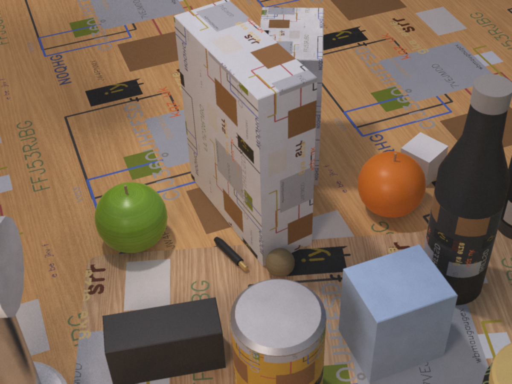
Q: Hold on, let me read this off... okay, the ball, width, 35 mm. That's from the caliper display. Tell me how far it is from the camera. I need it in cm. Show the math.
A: Real span = 3.5 cm (your figure)
Opposite edges: (269, 252), (290, 272)
Apparent span = sqrt((290 - 269)**2 + (272 - 252)**2) = 29 px
Focal length ~ 790 px
Depth = focal length * real span / apparent span = 790 * 3.5 / 29 = 95.3 cm
